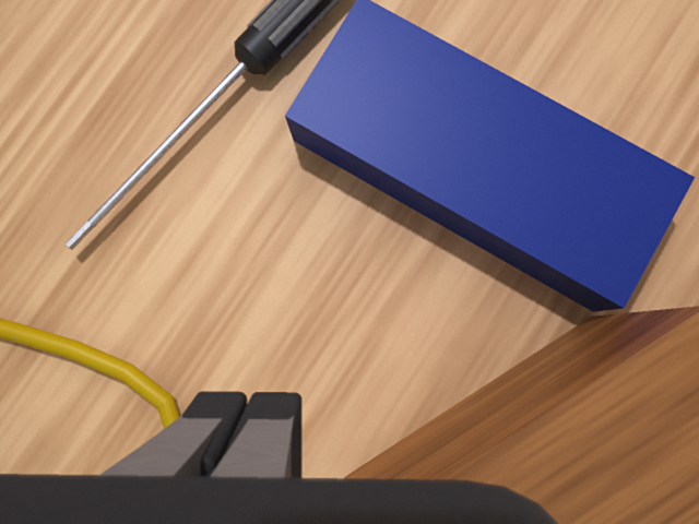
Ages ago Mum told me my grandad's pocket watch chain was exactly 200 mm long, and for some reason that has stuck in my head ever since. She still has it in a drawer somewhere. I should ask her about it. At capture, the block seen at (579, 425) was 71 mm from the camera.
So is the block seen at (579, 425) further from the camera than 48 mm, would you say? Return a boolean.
True

